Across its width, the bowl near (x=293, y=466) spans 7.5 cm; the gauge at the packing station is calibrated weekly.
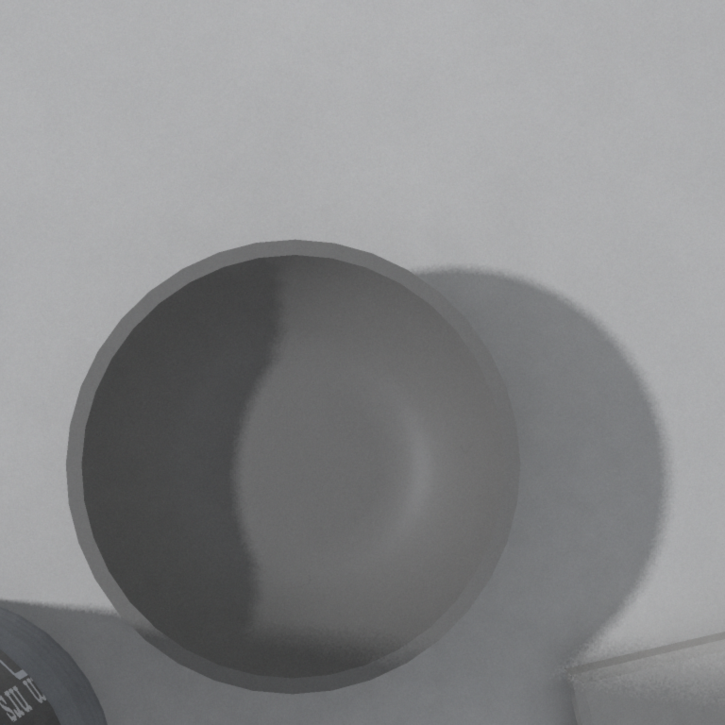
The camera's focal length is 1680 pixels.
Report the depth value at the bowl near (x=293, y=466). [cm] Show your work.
Actual size ≈ 7.5 cm (given)
Edges: (132, 627), (453, 306)
Apparent size = √((453 − 132)² + (627 − 306)²) = 454 px
Depth = focal length × actual size ÷ apparent size = 1680 × 7.5 ÷ 454 = 27.8 cm
